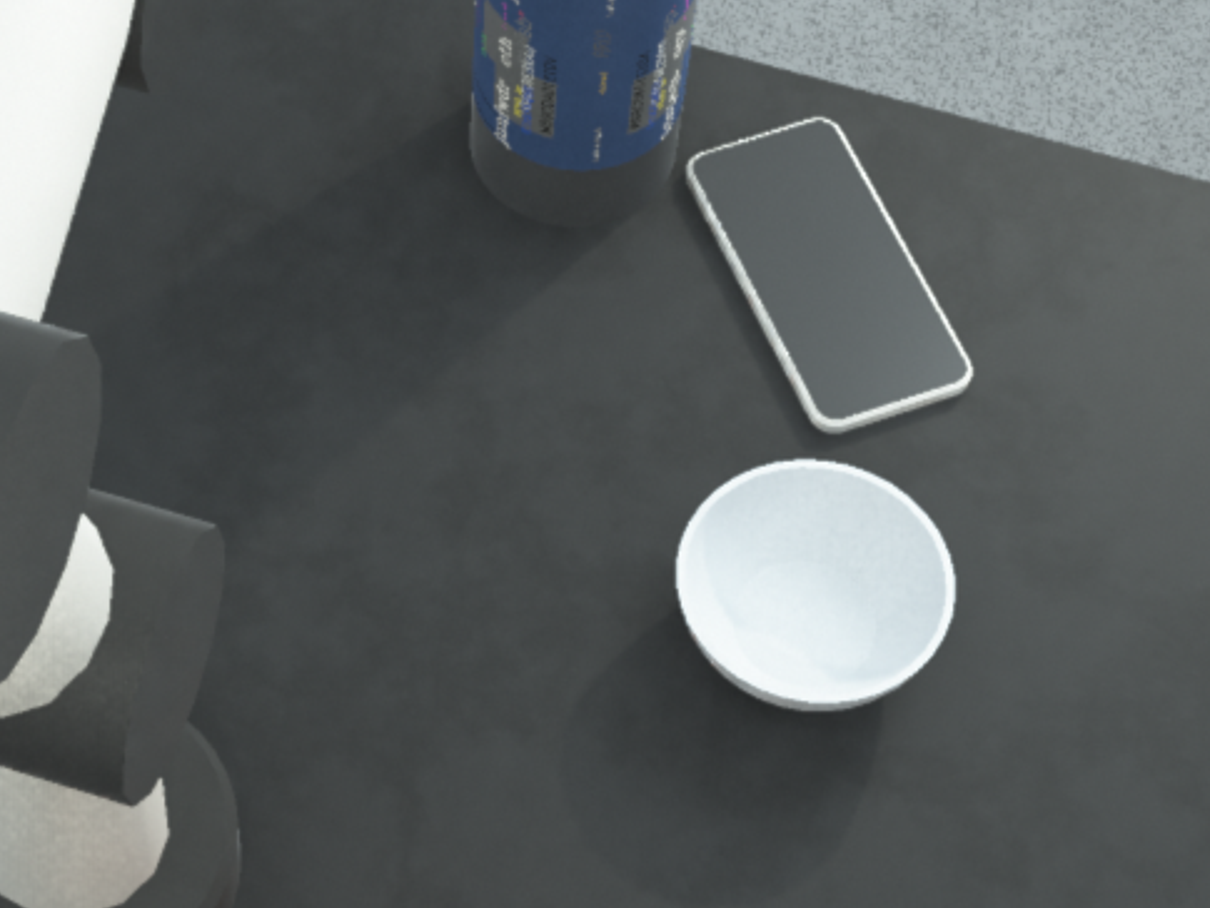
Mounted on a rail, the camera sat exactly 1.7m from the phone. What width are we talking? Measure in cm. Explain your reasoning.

Depth: about 170.0 cm (given)
Endpoints: (756, 311), (898, 237)
Apparent size = sqrt((898 - 756)^2 + (311 - 237)^2) = 160 px
Focal length: about 3110 px
Physical size = depth * apparent size / focal length = 170.0 * 160 / 3110 = 8.7 cm
